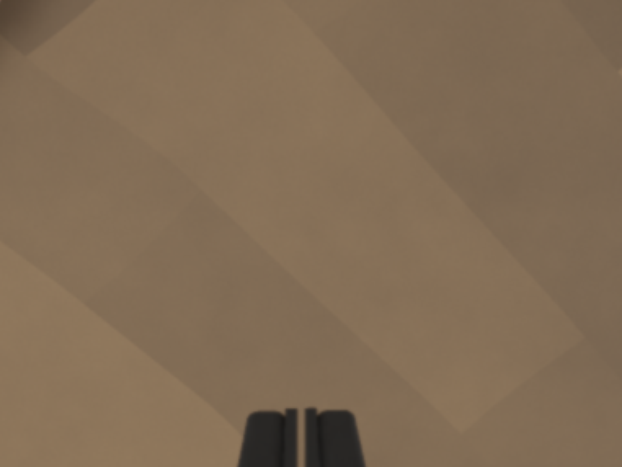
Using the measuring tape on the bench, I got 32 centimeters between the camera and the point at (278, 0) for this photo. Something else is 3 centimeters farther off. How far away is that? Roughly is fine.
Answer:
35 centimeters.
